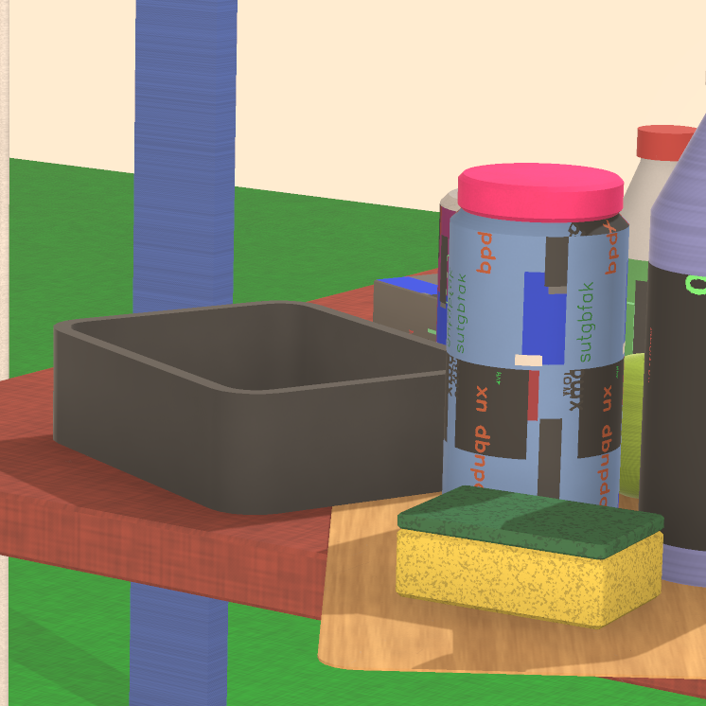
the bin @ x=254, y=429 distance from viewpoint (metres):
1.5
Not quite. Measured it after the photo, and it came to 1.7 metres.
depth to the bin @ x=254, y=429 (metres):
1.7
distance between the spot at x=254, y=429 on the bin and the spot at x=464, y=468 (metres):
0.1
